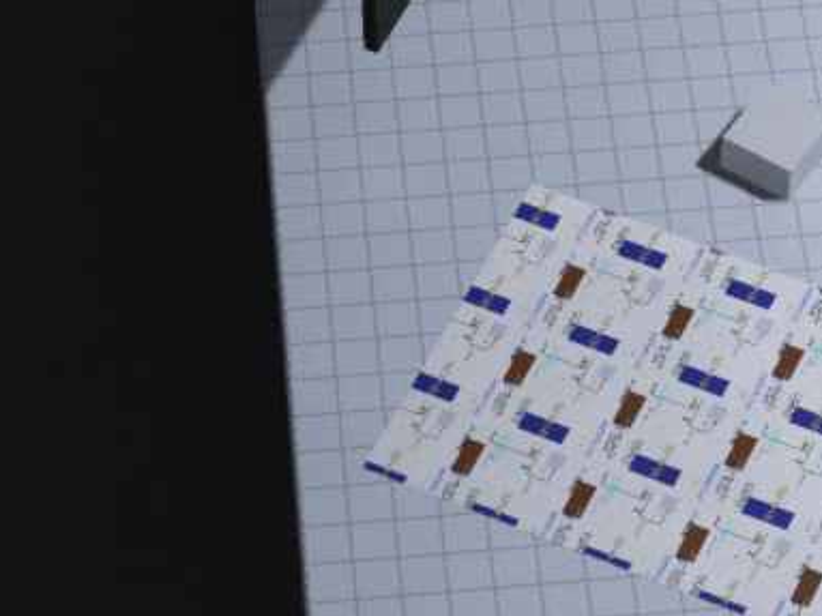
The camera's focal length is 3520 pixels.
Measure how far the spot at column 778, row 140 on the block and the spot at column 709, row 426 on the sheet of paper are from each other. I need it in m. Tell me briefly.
0.18 m

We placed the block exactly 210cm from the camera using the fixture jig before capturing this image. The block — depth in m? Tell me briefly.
No need to estimate: it's 2.1 m.

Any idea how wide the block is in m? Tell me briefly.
0.06 m wide.

